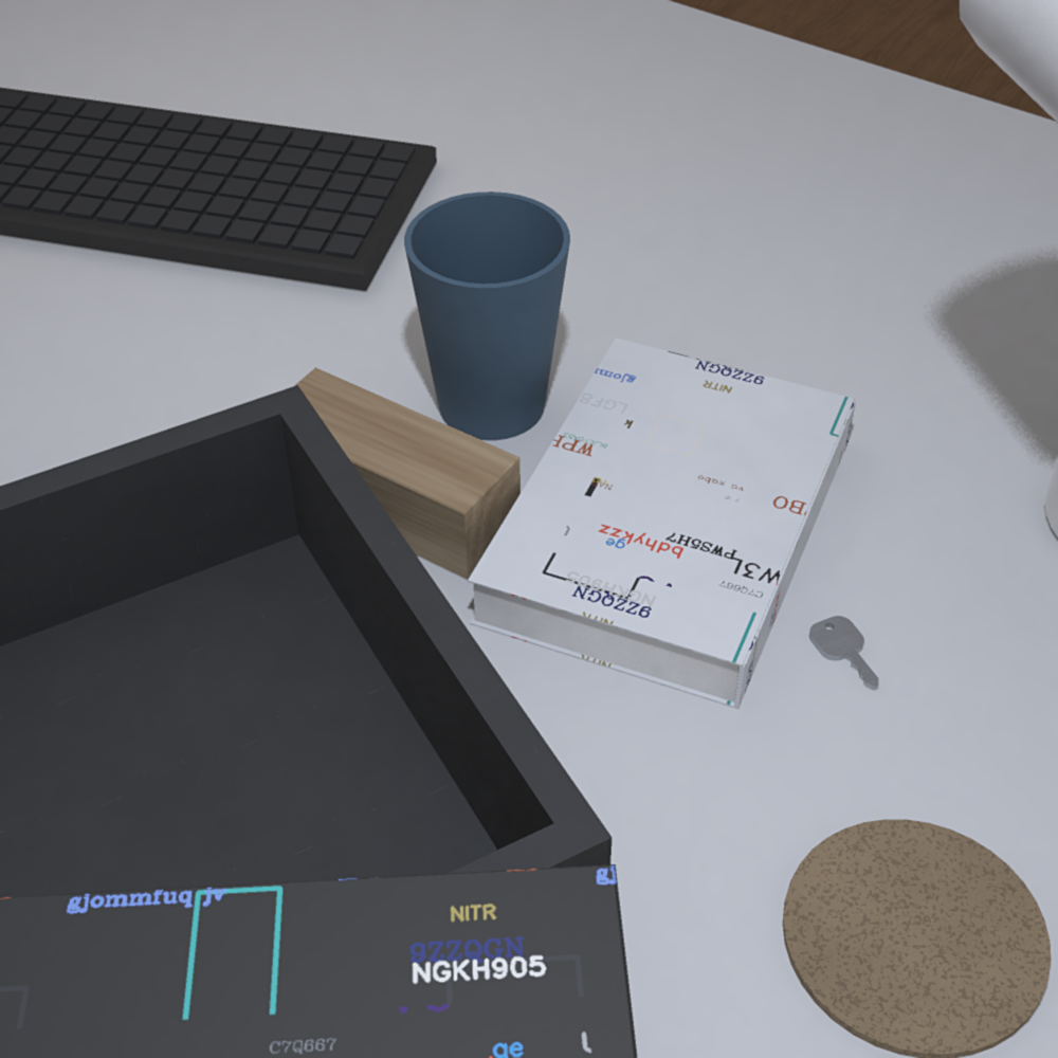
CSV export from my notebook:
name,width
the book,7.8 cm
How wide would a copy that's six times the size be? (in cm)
46.8 cm.
